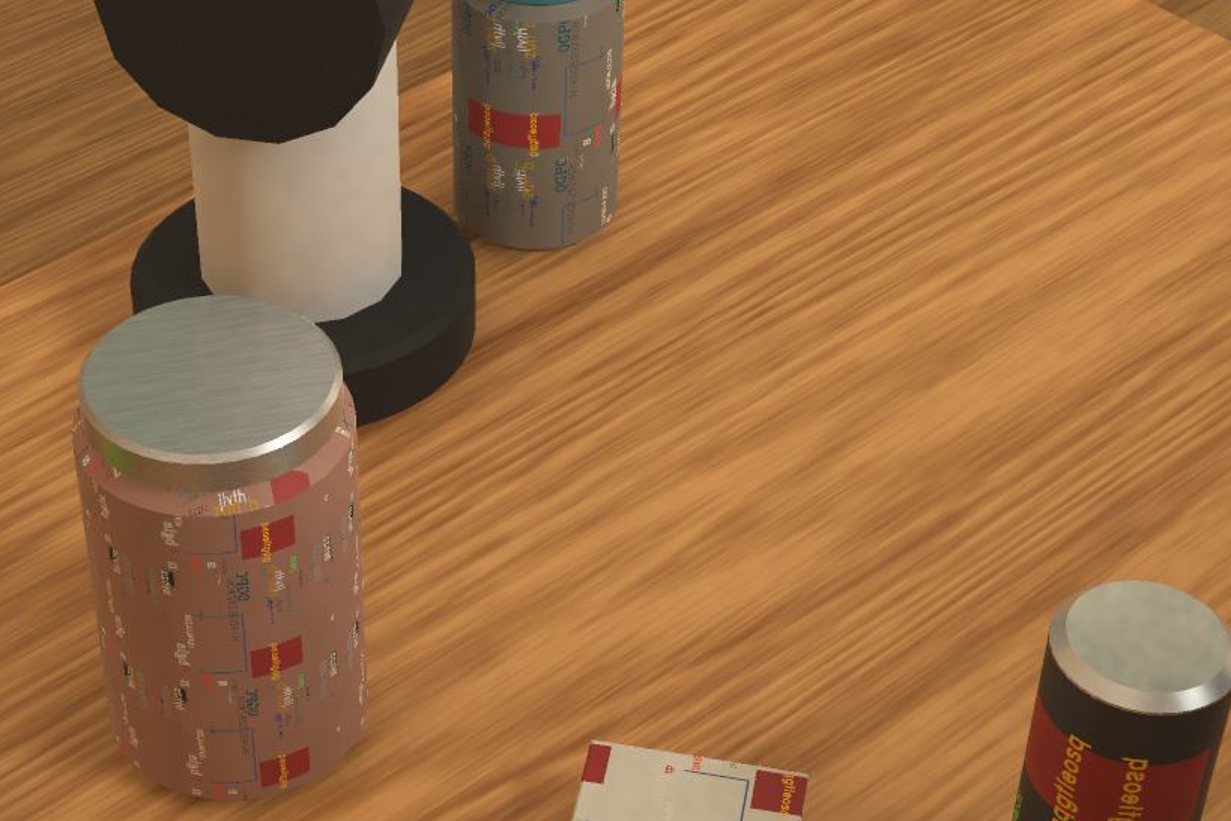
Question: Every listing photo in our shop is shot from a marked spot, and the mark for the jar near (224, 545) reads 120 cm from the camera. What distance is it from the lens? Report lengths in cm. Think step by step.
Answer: Depth = 120.0 cm (as stated)
So the depth is 120.0 cm.
